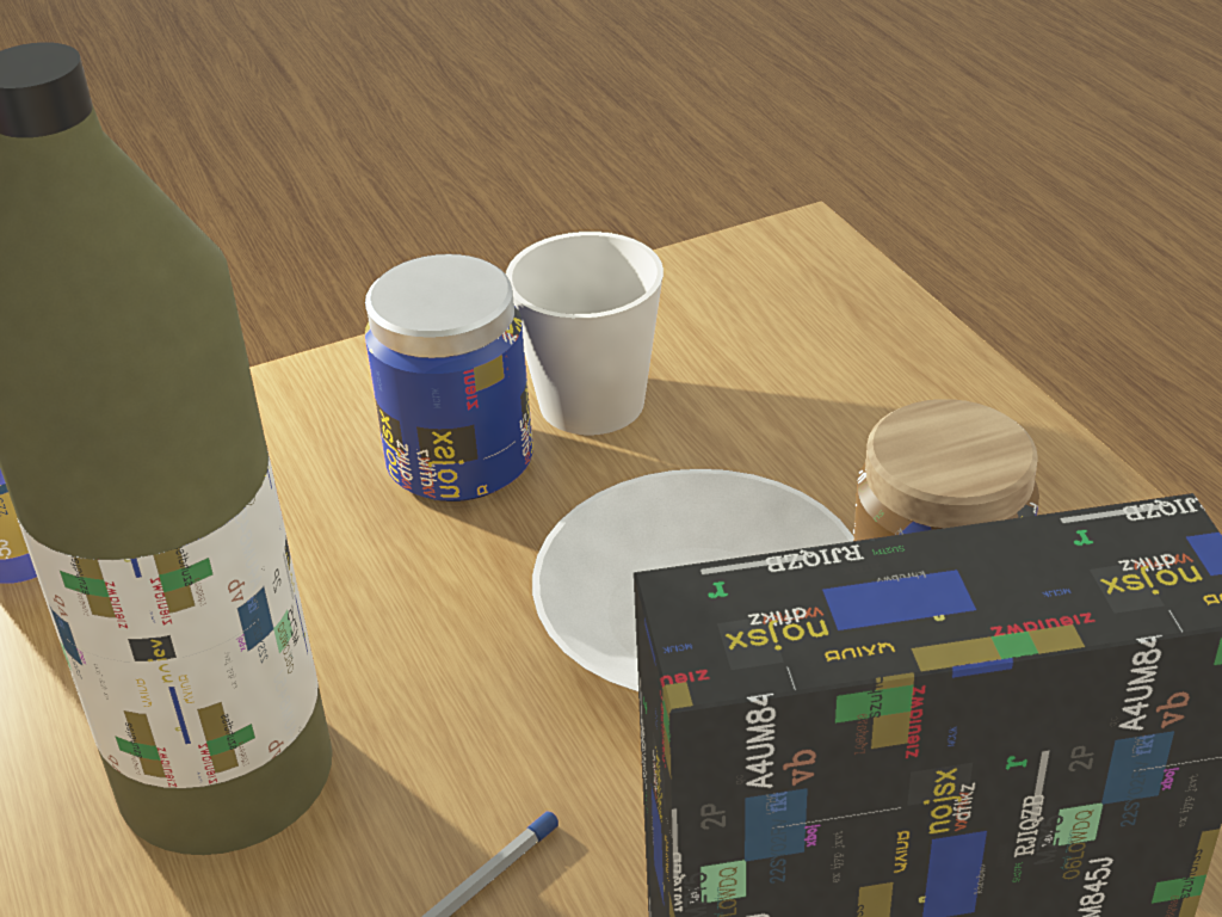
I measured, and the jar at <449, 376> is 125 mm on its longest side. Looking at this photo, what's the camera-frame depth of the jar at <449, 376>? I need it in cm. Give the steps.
True size ≈ 12.5 cm (from the question)
Opposite edges: (431, 255), (470, 499)
Apparent size = √((470 - 431)² + (499 - 255)²) = 247 px
Focal length ≈ 1690 px
Depth = focal length × true size / apparent size = 1690 × 12.5 / 247 = 85.5 cm
